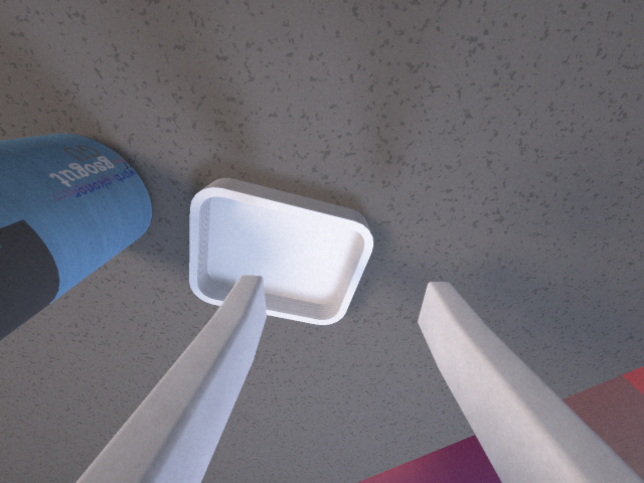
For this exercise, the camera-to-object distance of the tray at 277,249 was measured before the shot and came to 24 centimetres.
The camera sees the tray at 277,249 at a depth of 24 centimetres.
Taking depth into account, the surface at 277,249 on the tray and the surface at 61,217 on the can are 14 centimetres apart.
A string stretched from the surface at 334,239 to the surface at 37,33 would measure 25 centimetres.
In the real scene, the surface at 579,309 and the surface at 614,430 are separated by 129 centimetres, point to point.
